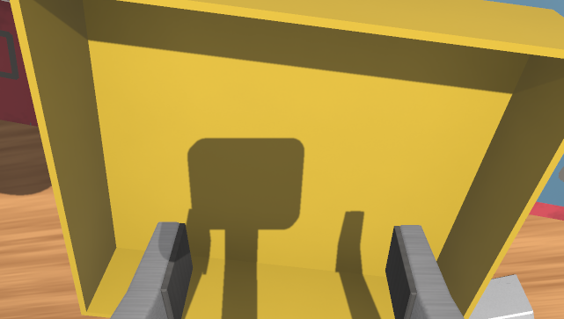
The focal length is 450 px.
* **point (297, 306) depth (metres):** 0.216
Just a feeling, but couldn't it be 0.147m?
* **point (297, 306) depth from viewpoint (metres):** 0.216
